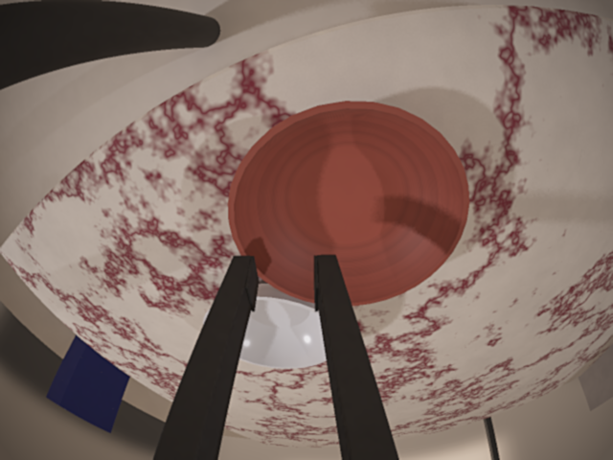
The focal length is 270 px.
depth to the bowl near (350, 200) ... 14.9 cm
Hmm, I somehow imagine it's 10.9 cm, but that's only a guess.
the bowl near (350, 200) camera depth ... 14.9 cm
